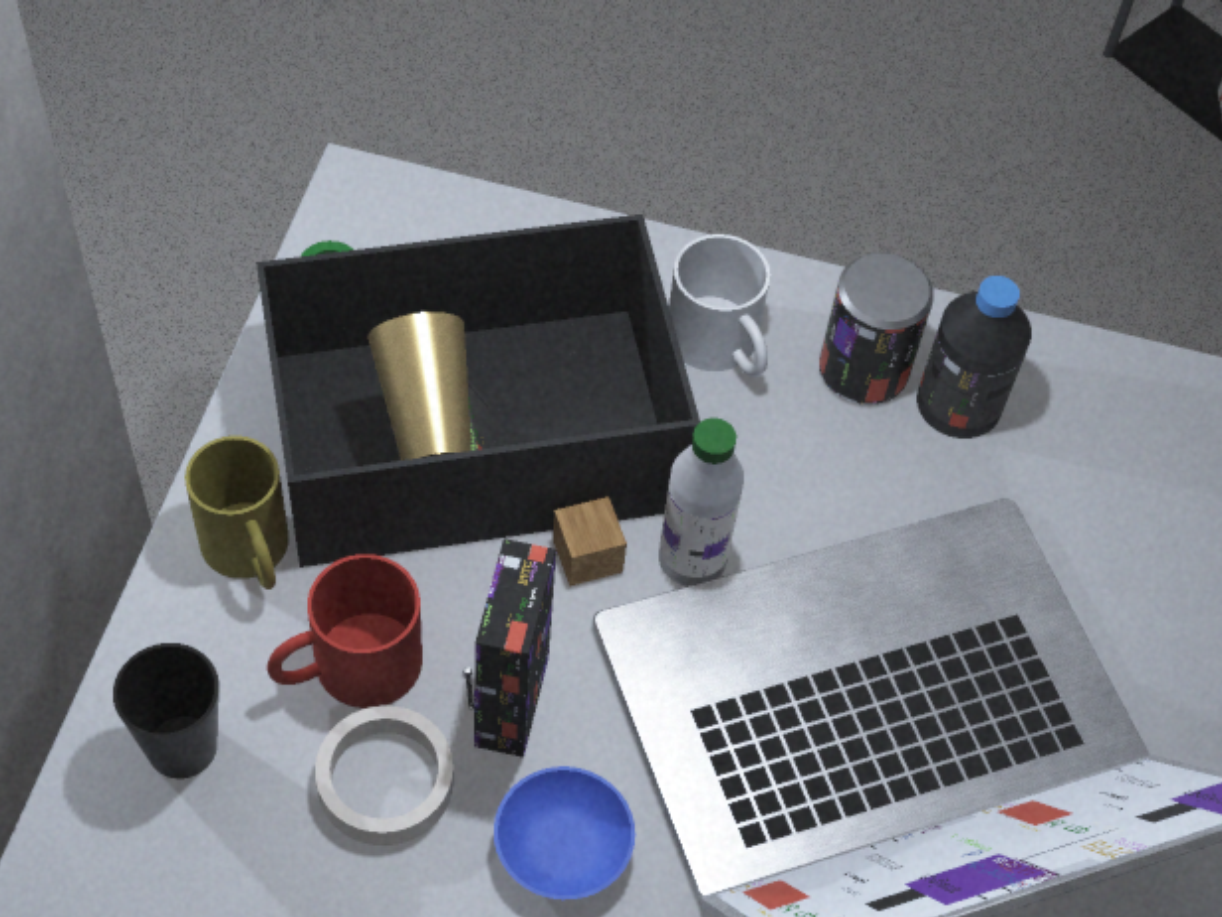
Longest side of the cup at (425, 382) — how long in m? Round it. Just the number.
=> 0.1
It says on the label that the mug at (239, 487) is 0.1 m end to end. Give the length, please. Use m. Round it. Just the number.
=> 0.1
